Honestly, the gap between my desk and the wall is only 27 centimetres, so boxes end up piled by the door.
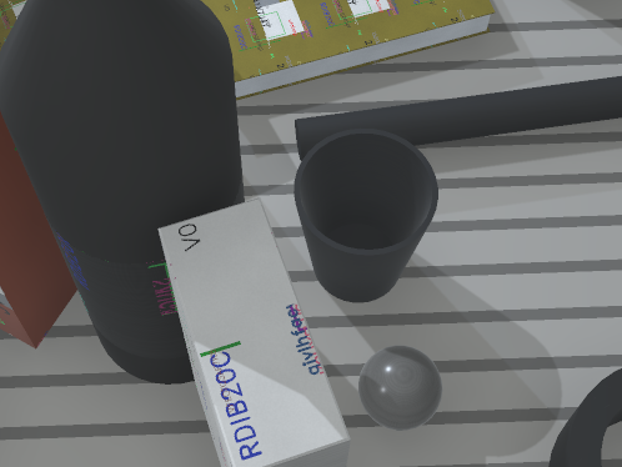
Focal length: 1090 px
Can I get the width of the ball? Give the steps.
Distance from the camera ≈ 54.7 cm
Opposite edges: (359, 387), (441, 387)
Span in the image = 441 - 359 = 82 px
Physical span = distance from the camera × span in the image / focal length = 54.7 × 82 / 1090 = 4.1 cm
